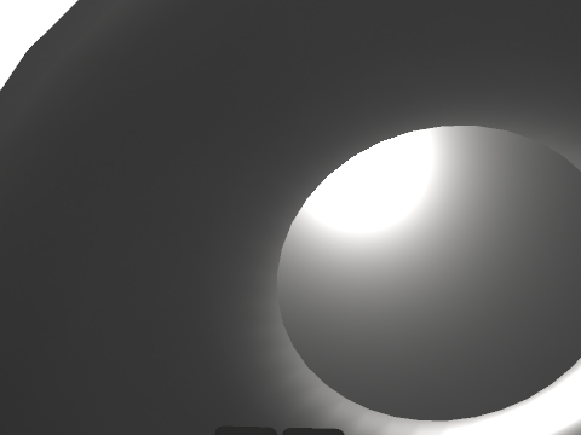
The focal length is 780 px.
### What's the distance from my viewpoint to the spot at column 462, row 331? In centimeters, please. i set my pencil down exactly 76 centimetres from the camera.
Roughly 16.6 centimeters from the viewpoint.

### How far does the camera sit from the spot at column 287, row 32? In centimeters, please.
Estimated at 12.6 centimeters.

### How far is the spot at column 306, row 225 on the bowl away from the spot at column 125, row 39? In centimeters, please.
Around 6.3 centimeters, point to point.

